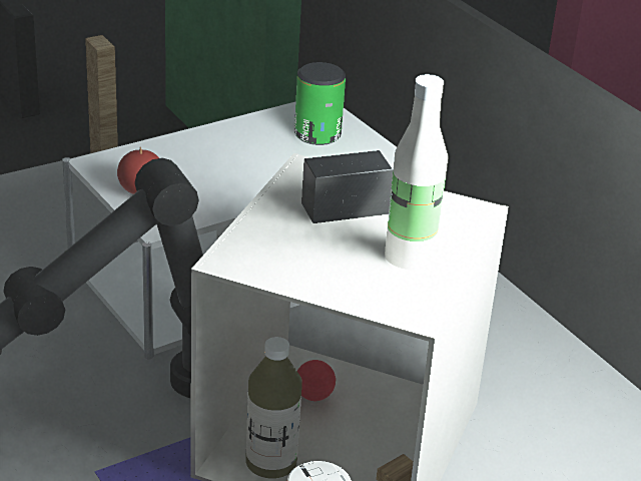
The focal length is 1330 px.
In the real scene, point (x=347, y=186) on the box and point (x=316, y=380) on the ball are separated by 0.32m, point to point.
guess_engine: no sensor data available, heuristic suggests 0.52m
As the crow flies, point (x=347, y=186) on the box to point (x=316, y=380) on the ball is 0.32m.
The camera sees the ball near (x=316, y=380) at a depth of 1.8m.
